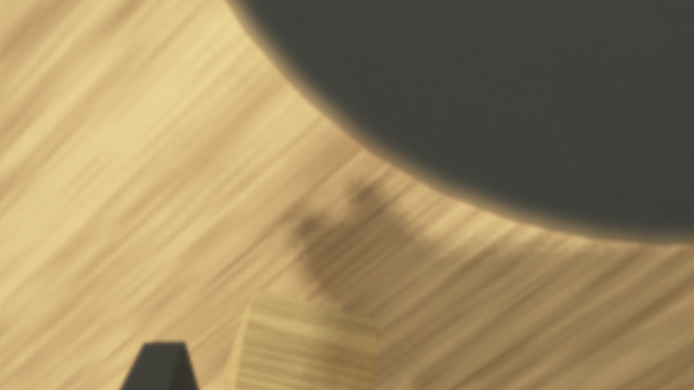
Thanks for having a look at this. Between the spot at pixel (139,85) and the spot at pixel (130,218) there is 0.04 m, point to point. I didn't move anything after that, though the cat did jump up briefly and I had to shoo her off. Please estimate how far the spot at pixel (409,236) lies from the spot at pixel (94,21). 0.09 m
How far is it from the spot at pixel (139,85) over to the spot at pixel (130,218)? 0.04 m
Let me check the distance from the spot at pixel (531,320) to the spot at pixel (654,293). 0.03 m
